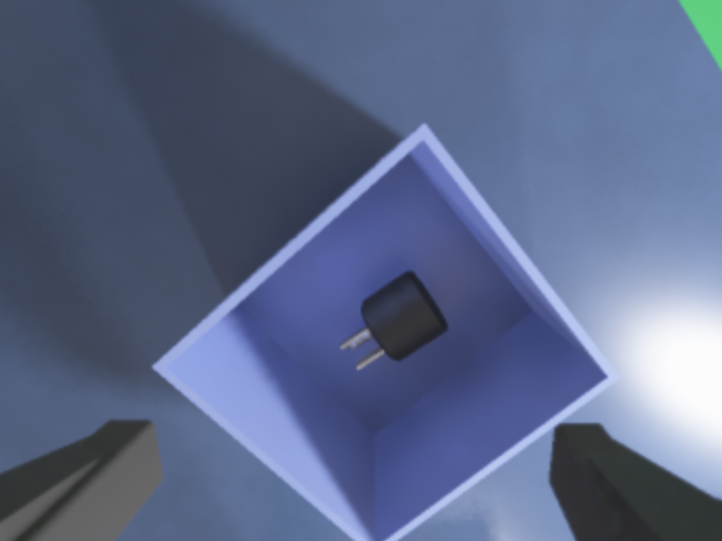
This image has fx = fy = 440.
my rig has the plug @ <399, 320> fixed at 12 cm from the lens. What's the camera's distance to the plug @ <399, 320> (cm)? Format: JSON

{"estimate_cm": 12}

